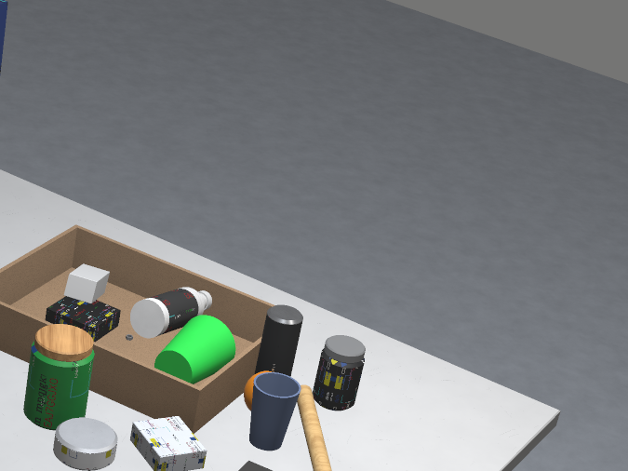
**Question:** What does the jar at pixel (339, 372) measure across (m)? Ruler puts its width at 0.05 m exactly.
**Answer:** 0.05 m.

